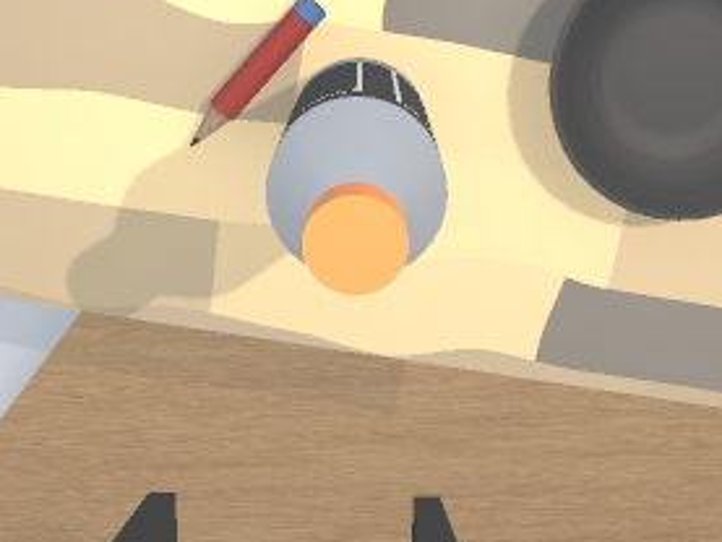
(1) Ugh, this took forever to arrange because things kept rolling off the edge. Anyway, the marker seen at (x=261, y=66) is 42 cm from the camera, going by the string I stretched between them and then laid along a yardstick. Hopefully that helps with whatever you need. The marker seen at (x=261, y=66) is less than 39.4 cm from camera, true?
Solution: No
